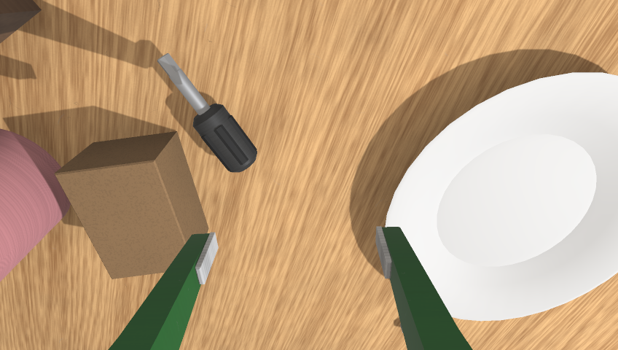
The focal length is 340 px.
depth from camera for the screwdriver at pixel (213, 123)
19.4 centimetres
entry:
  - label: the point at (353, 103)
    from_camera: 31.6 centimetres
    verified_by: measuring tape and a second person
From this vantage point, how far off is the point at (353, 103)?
31.6 centimetres
